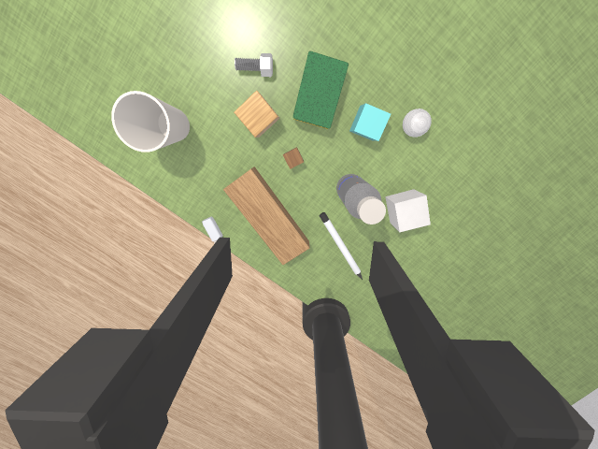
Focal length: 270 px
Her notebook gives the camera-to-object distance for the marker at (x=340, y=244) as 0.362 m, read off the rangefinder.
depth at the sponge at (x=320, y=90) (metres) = 0.289
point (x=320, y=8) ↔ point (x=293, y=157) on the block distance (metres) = 0.154
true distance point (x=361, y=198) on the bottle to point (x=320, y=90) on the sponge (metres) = 0.128
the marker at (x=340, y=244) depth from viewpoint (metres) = 0.362
